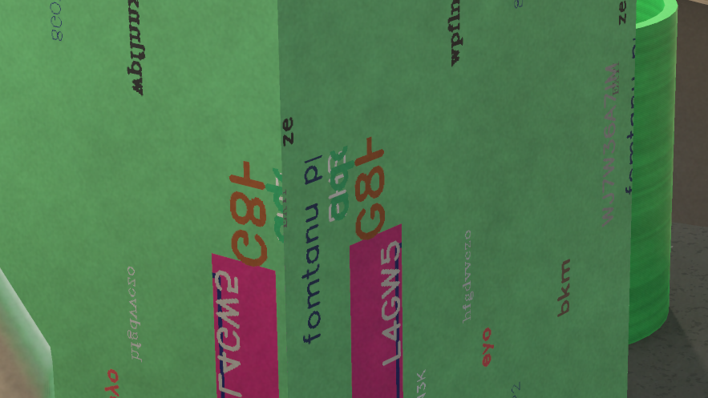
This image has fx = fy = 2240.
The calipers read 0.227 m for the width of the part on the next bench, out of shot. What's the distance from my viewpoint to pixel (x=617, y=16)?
That's 0.374 m.

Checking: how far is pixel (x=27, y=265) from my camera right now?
I'd say 0.354 m.

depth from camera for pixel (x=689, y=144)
2.9 m, roughly.

